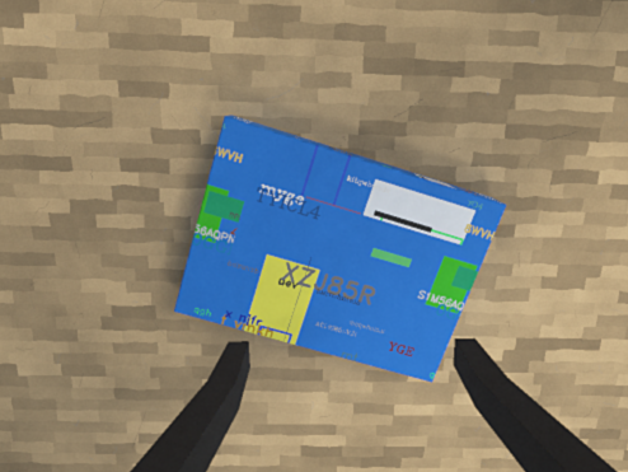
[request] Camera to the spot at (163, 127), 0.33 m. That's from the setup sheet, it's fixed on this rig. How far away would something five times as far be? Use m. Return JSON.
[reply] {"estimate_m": 1.65}
